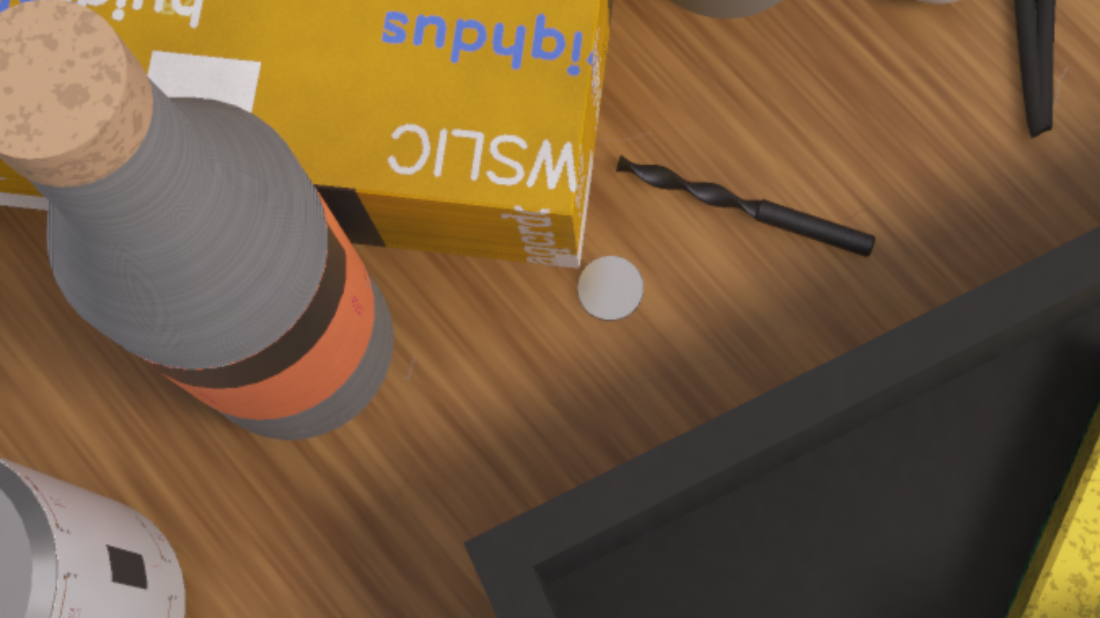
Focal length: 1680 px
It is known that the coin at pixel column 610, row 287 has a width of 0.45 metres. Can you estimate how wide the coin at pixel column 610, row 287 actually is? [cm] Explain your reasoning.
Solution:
0.45 metres can't be right, so I'll go by the picture.
Depth ≈ 52.0 cm
Edge pixels: (577, 288), (642, 288)
Size in pixels = 642 - 577 = 65 px
True size = depth × size in pixels / focal length = 52.0 × 65 / 1680 = 2.0 cm
